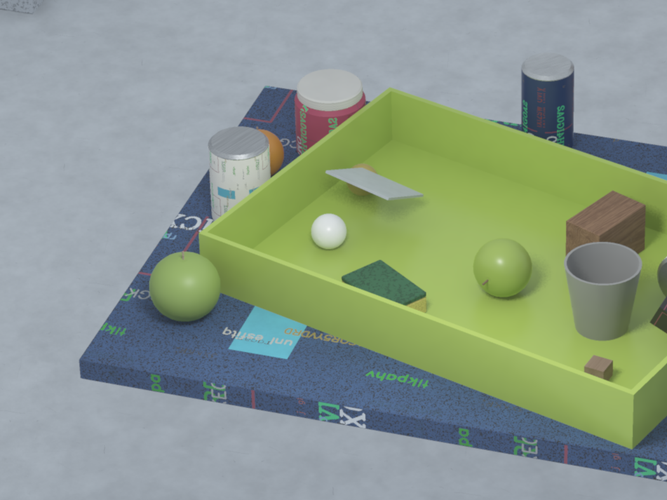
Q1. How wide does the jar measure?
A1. Approximately 0.09 metres.

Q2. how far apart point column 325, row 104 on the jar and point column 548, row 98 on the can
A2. Straight line: 0.28 metres.

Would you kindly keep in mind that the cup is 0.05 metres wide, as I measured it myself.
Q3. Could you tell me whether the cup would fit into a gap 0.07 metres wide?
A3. Yes

